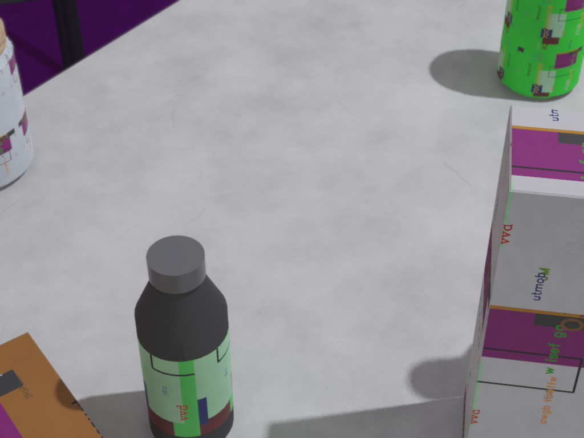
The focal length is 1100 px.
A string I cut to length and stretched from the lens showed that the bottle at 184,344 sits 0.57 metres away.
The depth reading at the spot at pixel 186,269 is 0.554 metres.
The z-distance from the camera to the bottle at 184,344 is 0.57 metres.
